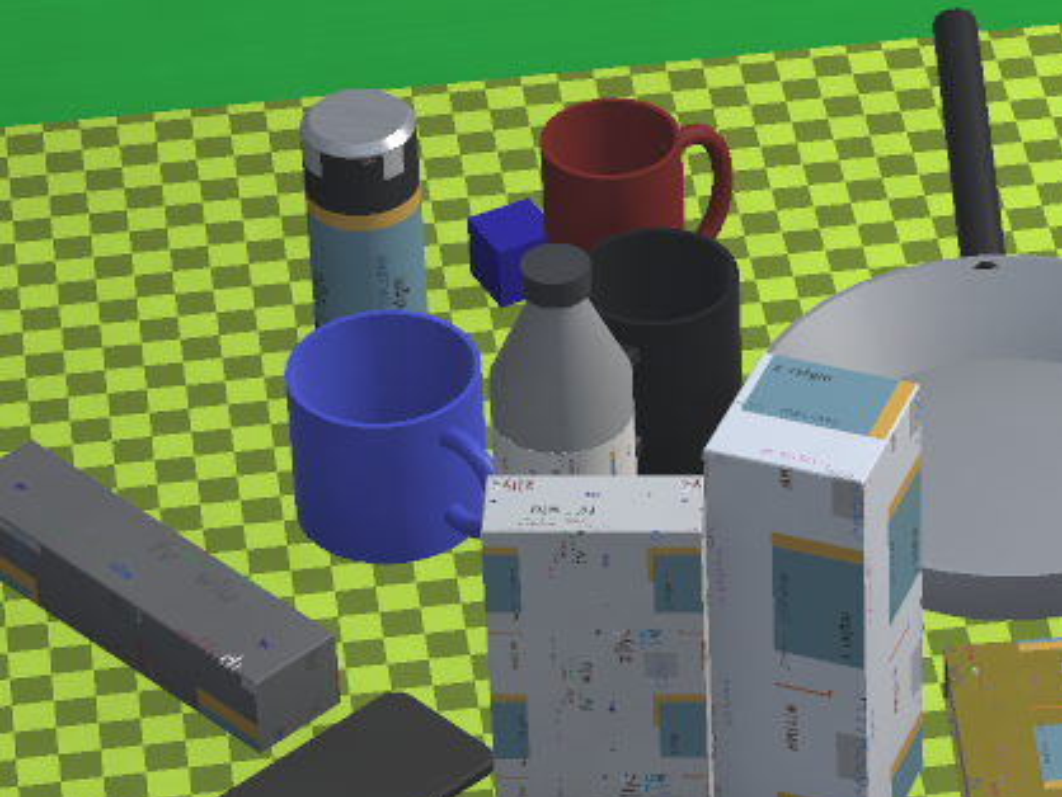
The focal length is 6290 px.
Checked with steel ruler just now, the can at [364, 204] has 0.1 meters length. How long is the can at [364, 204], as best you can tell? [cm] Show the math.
Real size = 10.0 cm (as stated)
There's nothing to calculate: the length is 10.0 cm.
